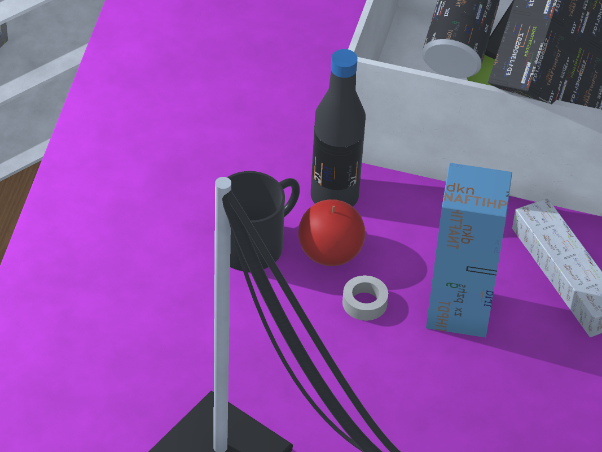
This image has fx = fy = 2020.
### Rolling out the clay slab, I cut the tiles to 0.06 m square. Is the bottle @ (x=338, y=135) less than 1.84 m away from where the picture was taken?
no

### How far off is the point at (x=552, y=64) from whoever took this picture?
2.35 m

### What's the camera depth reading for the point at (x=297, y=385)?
2.02 m

